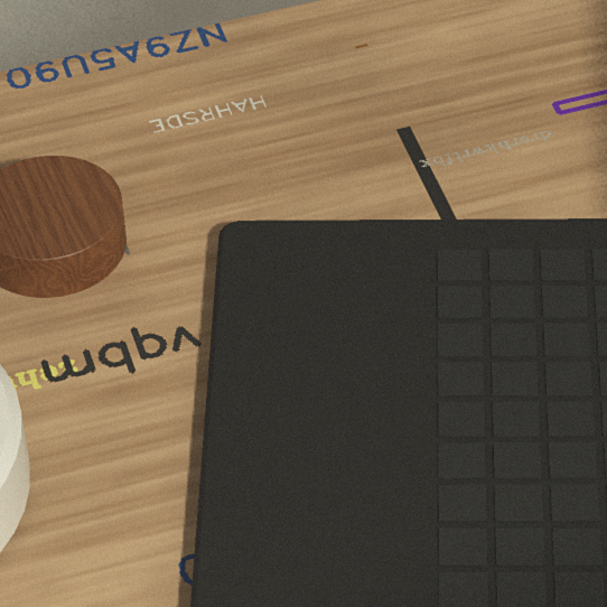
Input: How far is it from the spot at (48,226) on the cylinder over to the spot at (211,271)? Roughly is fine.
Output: 6cm
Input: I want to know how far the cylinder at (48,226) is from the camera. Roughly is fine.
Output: 102cm
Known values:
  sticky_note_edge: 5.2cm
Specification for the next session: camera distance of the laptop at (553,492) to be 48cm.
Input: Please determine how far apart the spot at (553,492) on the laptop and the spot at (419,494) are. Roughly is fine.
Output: 5cm
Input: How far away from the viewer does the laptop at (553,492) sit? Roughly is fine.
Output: 93cm
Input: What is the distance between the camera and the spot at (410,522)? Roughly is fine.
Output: 93cm
